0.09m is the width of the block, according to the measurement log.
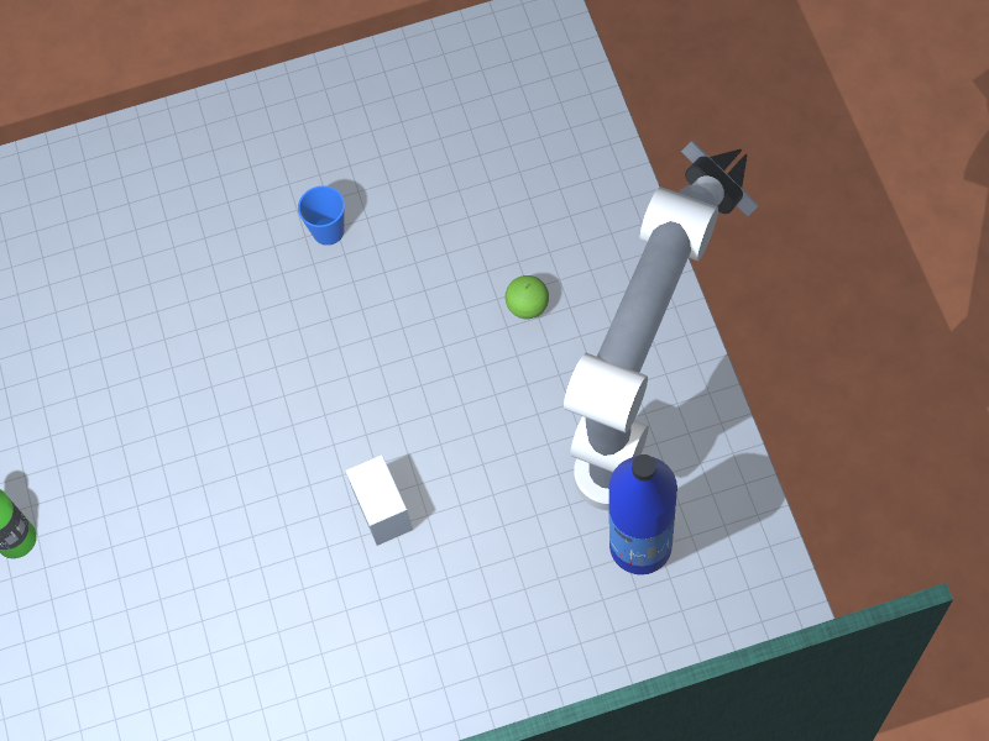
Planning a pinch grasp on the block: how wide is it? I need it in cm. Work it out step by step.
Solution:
Physical size = 9.0 cm (as stated)
Answer: 9.0 cm
